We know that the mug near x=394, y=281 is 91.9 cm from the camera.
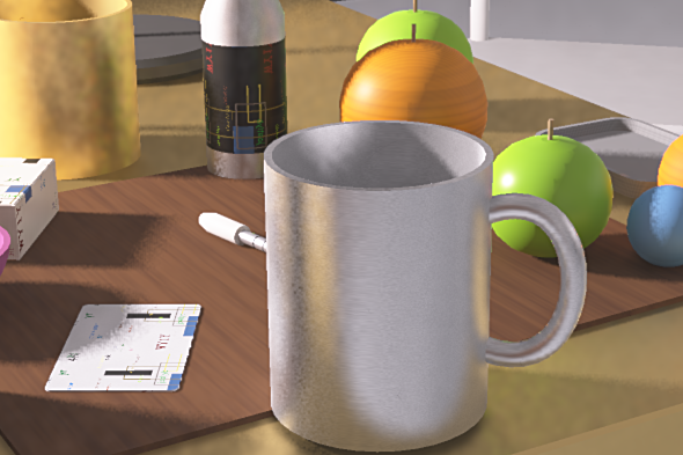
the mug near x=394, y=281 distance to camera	91.9 cm
